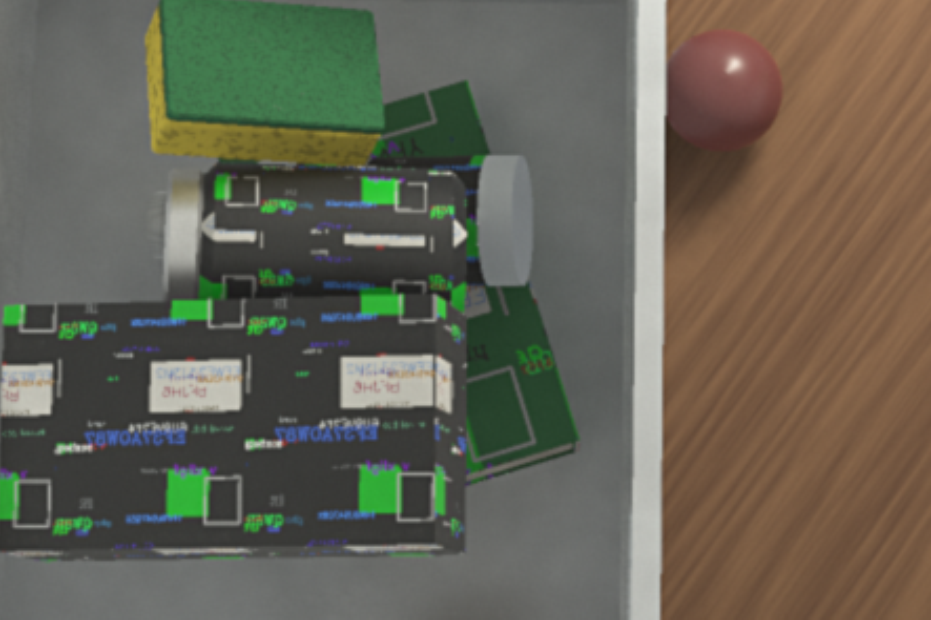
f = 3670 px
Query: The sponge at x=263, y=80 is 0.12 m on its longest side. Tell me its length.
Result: 0.12 m end to end.
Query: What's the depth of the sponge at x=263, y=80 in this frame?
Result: It's 1.89 m away.
